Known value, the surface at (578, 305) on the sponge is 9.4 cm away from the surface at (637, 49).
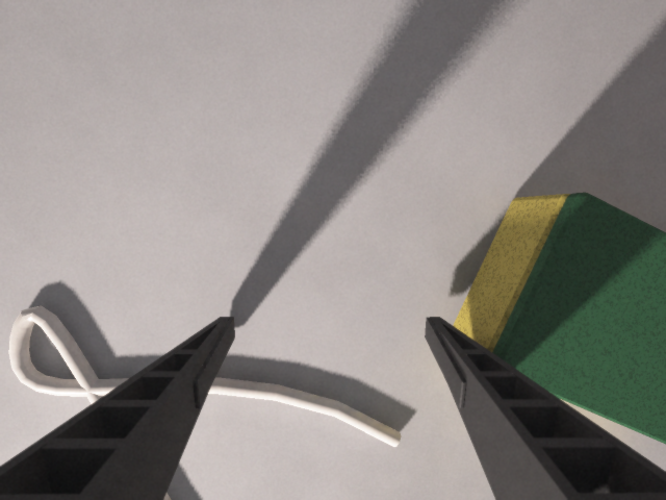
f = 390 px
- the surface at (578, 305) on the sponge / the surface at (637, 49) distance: 9.4 cm
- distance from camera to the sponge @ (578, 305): 10 cm
